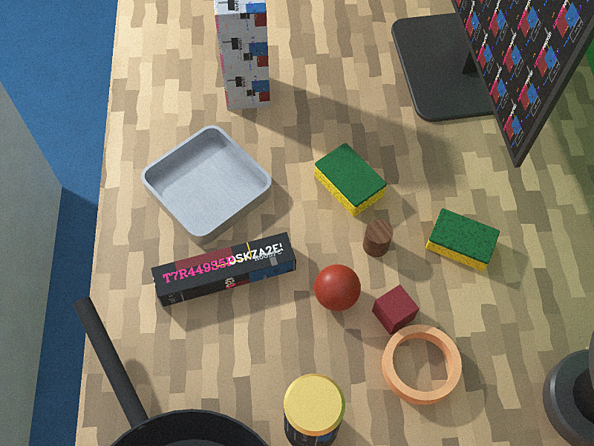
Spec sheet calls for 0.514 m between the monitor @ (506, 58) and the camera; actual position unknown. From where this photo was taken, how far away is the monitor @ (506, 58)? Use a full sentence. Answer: Seen from the camera, the monitor @ (506, 58) lies at a depth of 0.858 m.
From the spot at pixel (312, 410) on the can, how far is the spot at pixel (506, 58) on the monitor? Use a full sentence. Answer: As the crow flies, the spot at pixel (312, 410) on the can to the spot at pixel (506, 58) on the monitor is 0.523 m.
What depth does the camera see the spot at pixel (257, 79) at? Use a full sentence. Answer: The scene depth at the spot at pixel (257, 79) is 0.966 m.
